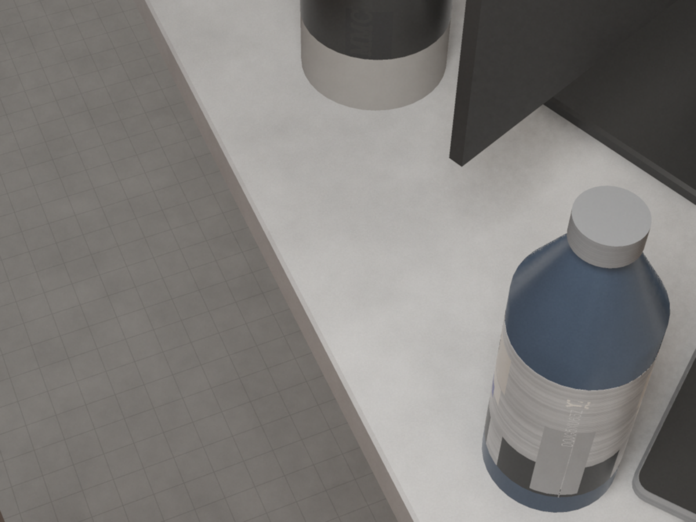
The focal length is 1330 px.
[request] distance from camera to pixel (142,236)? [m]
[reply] Looks like 1.664 m.
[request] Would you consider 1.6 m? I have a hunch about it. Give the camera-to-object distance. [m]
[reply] It's roughly 1.664 m from the lens.
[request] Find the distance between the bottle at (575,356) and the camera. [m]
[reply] Close to 0.52 m.
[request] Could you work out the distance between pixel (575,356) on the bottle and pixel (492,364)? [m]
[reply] approx 0.148 m
